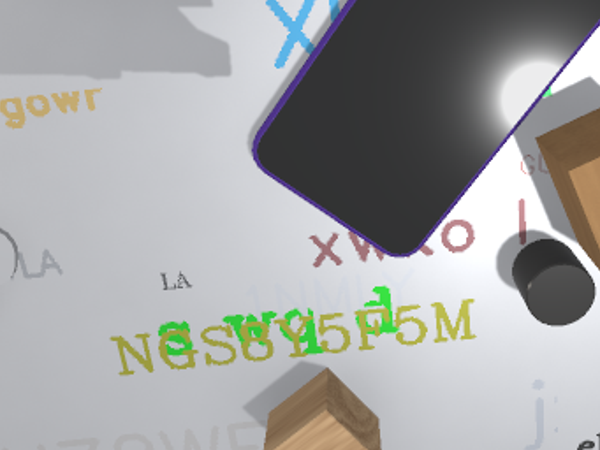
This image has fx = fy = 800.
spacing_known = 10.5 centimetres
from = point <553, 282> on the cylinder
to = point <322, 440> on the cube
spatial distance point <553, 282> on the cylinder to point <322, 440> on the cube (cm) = 10.5
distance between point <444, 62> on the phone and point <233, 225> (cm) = 10
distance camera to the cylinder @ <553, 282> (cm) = 28.3
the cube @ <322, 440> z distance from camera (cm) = 30.1
